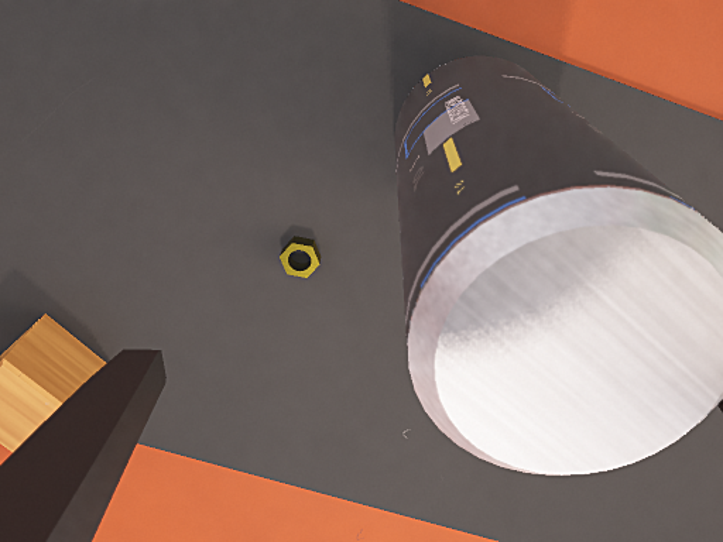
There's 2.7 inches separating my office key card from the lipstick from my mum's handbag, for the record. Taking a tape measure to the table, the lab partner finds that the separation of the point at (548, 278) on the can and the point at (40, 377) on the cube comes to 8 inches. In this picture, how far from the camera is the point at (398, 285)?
Approximately 9.5 inches

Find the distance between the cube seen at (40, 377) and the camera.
Approximately 9.1 inches

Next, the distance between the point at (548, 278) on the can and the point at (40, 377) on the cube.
8 inches

